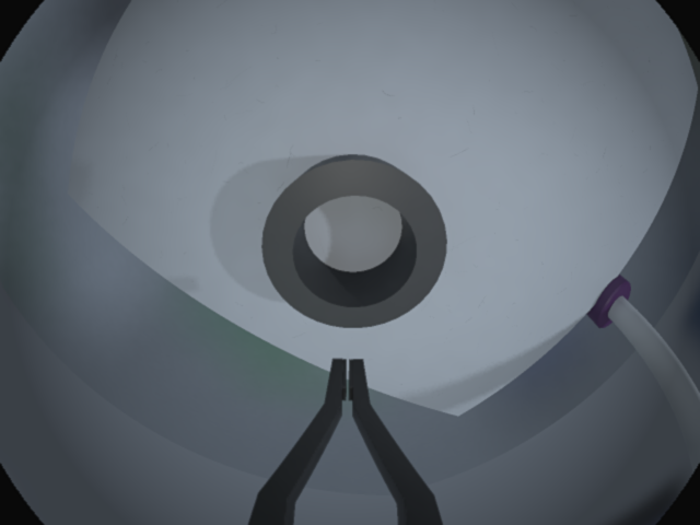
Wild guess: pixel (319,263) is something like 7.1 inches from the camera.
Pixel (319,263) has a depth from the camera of 7.9 inches.
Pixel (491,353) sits 10.7 inches from the camera.
